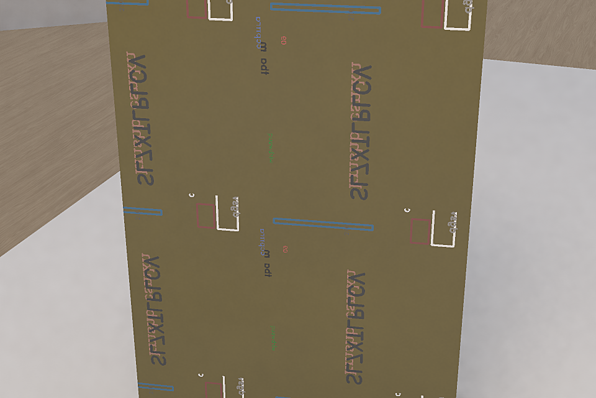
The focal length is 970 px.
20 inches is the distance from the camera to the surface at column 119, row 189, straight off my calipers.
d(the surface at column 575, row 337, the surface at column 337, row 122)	7 inches.
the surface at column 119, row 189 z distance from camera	20 inches.
